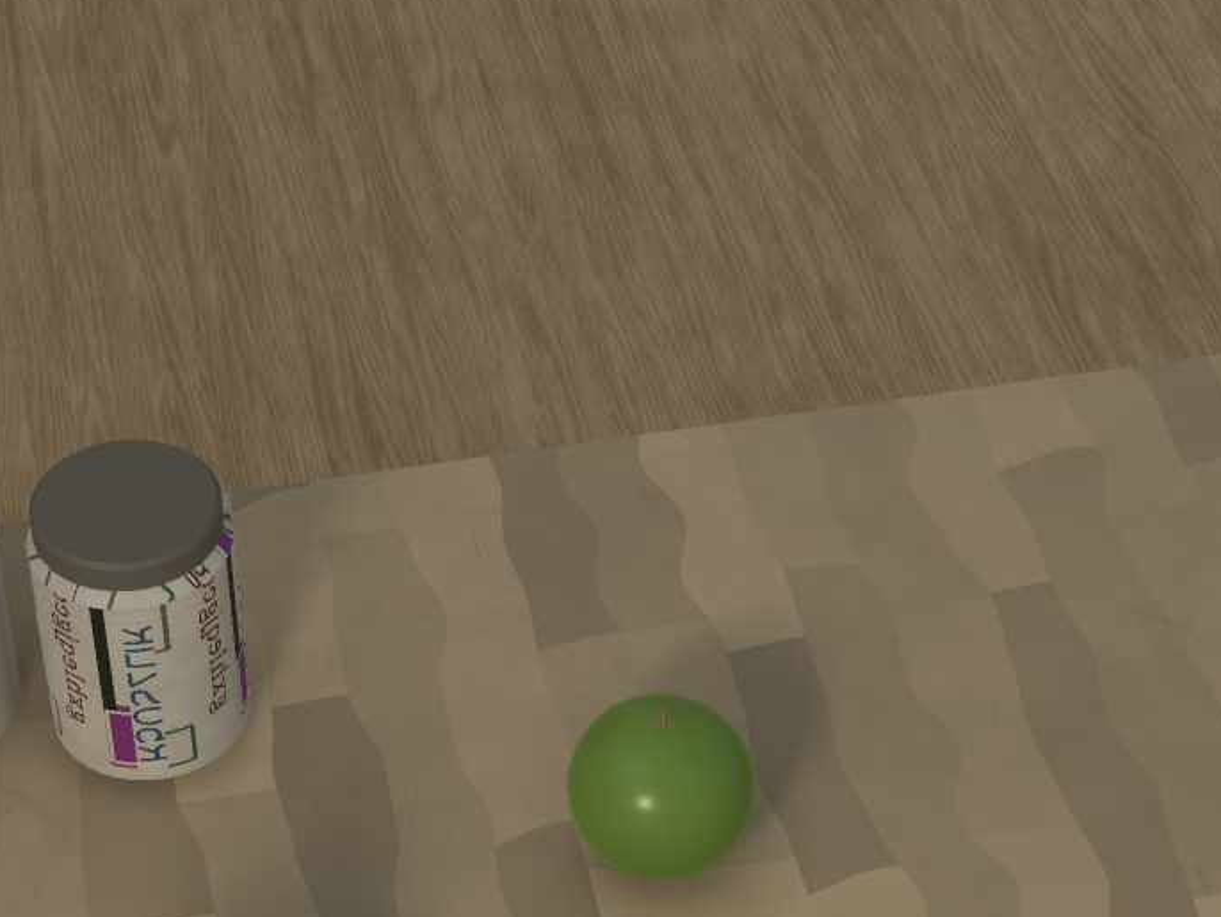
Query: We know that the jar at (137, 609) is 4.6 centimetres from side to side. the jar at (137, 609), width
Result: 4.6 centimetres
